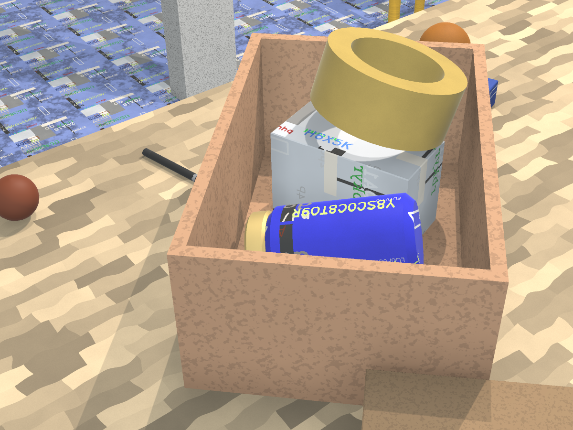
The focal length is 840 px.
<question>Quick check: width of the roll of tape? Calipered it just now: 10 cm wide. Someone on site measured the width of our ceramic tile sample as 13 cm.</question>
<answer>10 cm</answer>
